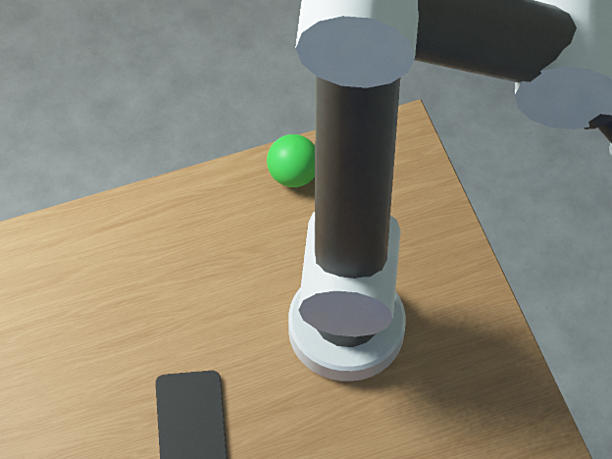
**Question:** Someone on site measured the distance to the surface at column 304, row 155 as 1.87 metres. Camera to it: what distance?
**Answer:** 1.87 metres

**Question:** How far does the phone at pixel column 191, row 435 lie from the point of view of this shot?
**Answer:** 1.76 metres

